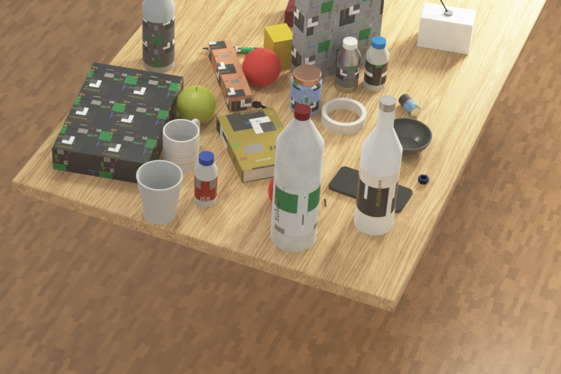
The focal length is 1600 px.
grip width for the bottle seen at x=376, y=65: 0.05 m
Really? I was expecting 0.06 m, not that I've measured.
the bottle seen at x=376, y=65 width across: 0.05 m
